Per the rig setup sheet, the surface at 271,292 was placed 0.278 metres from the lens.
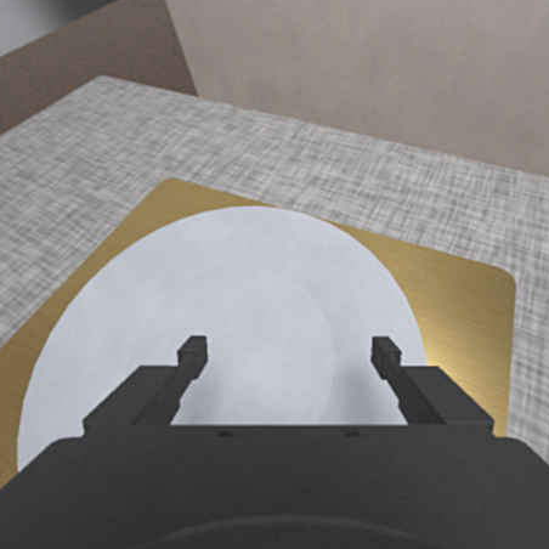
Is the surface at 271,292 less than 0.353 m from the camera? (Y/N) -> Y
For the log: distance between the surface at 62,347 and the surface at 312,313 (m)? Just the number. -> 0.227
